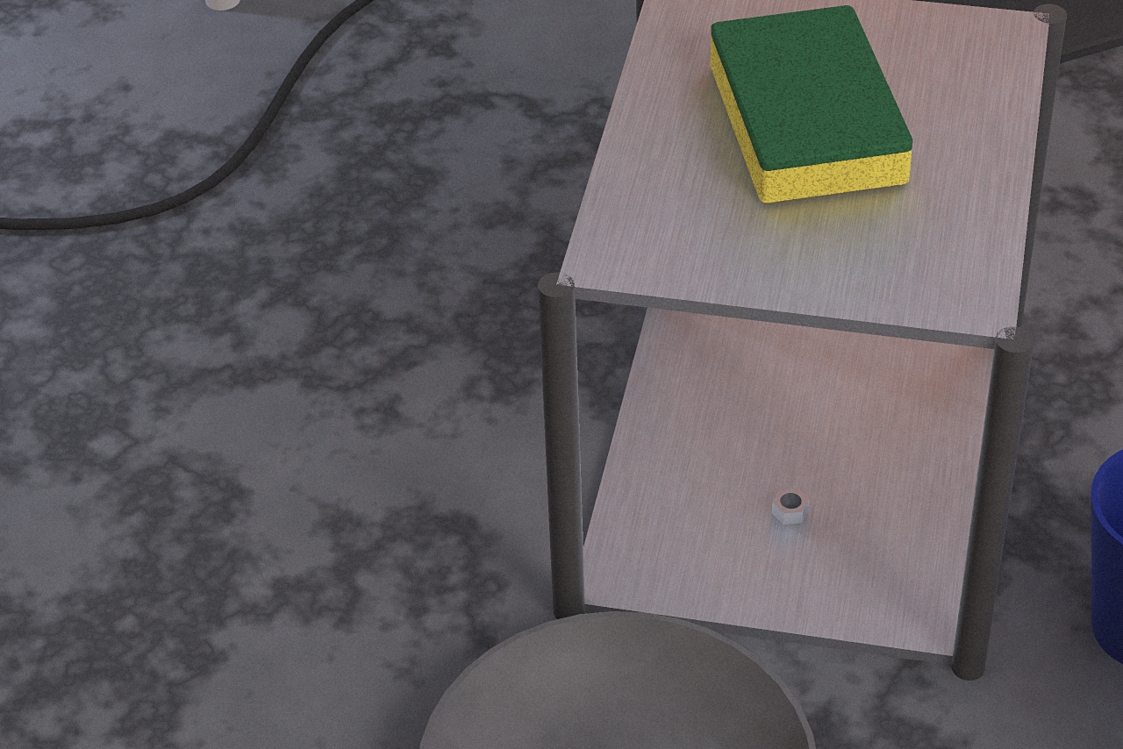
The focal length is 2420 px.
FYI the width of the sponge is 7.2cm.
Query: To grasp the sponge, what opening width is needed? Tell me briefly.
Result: For the sponge, the width is 7.2cm.
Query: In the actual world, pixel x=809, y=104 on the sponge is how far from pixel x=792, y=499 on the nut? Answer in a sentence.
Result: Taking depth into account, pixel x=809, y=104 on the sponge and pixel x=792, y=499 on the nut are 22.8cm apart.
